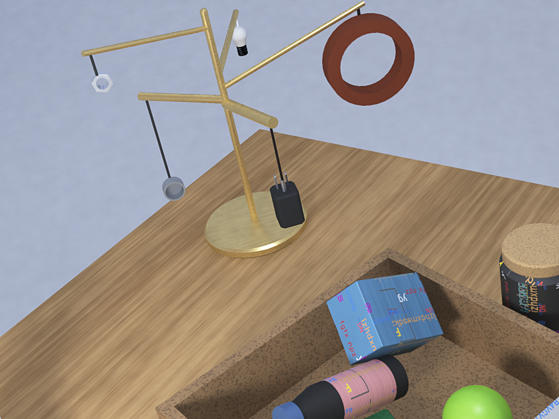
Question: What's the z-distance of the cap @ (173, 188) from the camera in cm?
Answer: ~120.3 centimeters

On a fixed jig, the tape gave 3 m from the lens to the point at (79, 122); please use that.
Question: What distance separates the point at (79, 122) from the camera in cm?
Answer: 300 centimeters

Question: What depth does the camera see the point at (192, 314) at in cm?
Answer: ~107.5 centimeters

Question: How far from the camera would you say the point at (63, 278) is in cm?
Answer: ~227.1 centimeters

